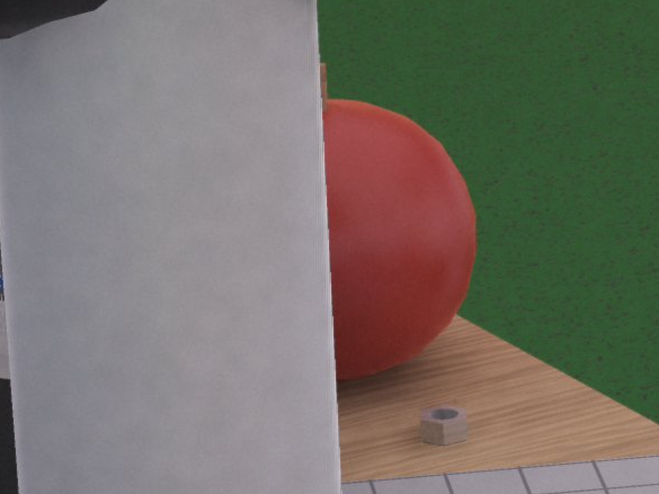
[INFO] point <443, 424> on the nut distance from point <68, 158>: 25 centimetres
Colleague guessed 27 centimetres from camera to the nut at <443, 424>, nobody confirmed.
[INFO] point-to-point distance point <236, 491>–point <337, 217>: 24 centimetres
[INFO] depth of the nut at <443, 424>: 103 centimetres
